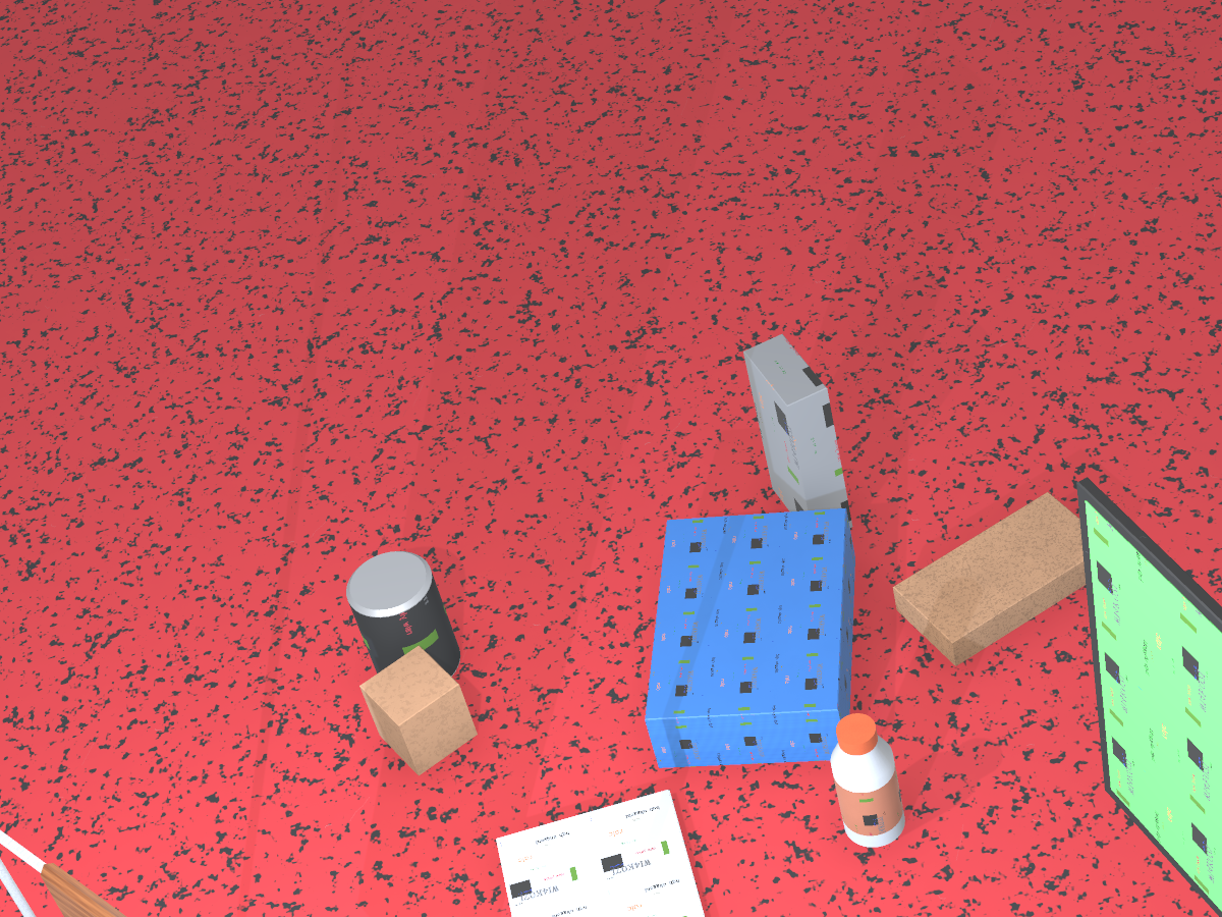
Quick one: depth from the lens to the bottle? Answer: about 184 centimetres
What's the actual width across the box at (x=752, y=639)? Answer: about 16 centimetres
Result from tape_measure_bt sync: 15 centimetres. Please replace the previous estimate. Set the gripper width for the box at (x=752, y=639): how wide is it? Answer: 15 centimetres
